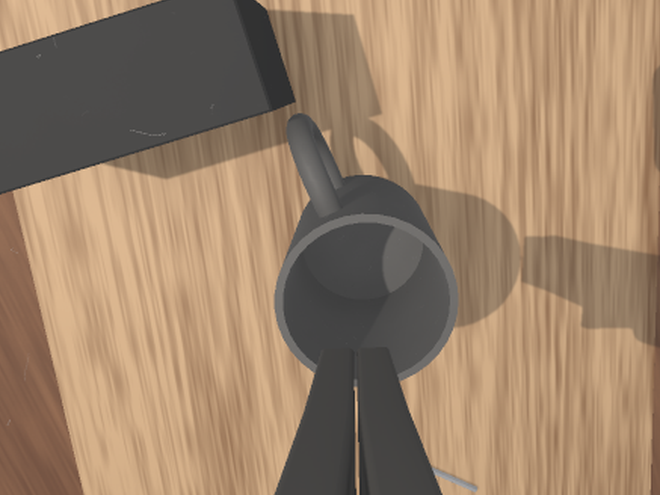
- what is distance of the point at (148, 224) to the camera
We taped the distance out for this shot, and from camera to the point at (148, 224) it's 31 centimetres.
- 31 centimetres
